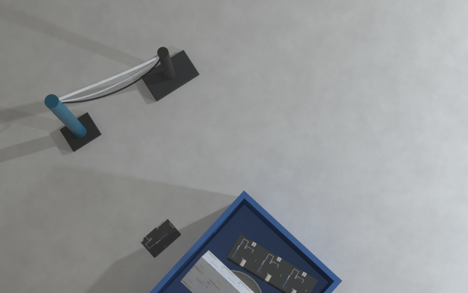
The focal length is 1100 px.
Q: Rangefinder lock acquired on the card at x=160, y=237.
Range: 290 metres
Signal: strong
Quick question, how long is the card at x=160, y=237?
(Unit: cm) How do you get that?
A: 290 metres can't be right, so I'll go by the picture.
Distance ≈ 265.9 cm
Edges: (147, 249), (173, 226)
Size in the image = √((173 − 147)² + (249 − 226)²) = 35 px
Physical size = distance × size in the image / focal length = 265.9 × 35 / 1100 = 8.5 cm
